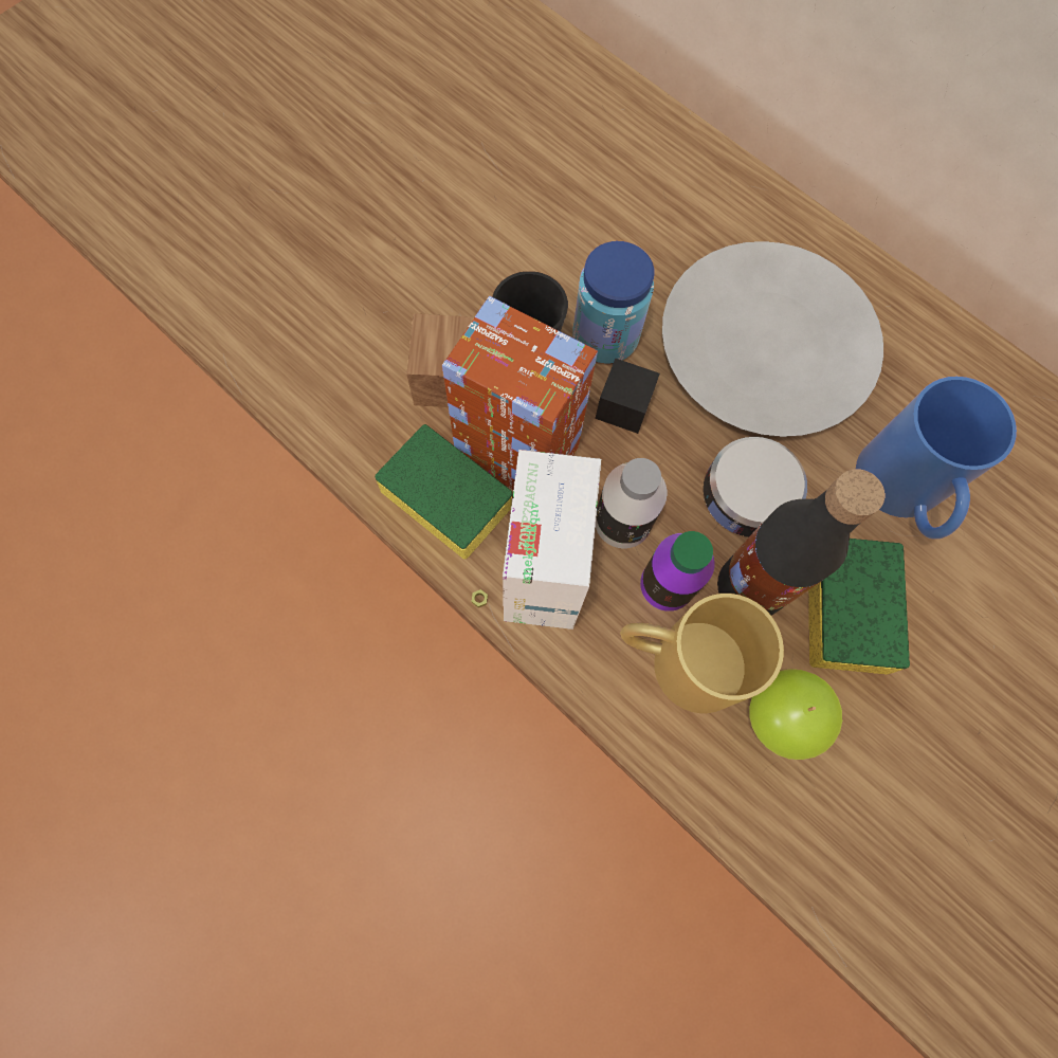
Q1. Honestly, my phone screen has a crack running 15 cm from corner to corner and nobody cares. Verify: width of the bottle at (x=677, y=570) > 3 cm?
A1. yes

